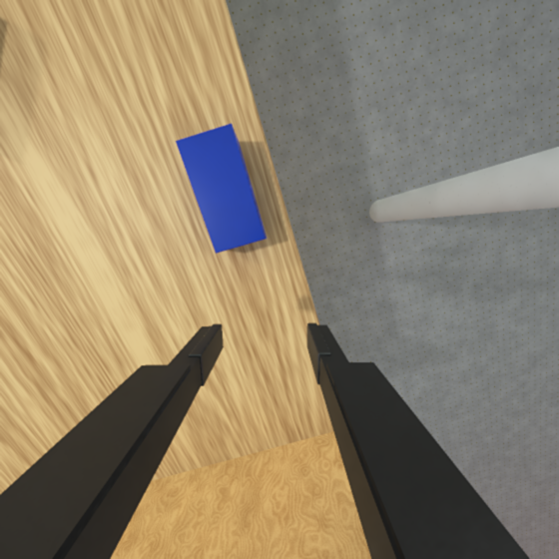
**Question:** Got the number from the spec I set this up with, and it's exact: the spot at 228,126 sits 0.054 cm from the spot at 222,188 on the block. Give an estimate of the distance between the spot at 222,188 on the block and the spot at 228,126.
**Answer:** 0.054 cm can't be right. It looks like about 0.054 metres.

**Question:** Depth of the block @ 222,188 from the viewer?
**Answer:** around 0.198 metres

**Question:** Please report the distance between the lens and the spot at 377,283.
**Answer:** around 0.912 metres

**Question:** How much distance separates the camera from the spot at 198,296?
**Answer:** around 0.265 metres

